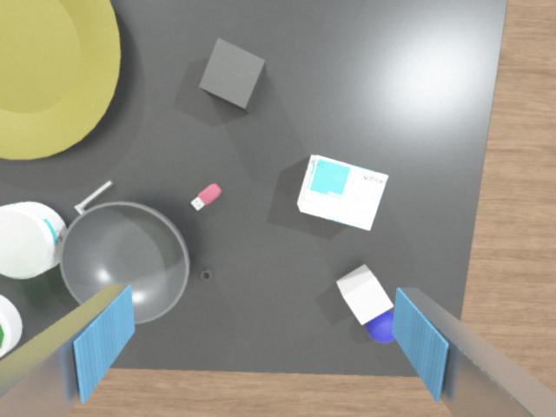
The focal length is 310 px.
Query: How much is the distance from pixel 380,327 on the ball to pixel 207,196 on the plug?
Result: 25.3 cm
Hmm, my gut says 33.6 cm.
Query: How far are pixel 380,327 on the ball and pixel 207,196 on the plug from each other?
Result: 25.3 cm
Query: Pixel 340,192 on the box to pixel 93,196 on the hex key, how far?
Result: 28.5 cm
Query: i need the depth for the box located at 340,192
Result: 32.2 cm
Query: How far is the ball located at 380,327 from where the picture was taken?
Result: 36.5 cm
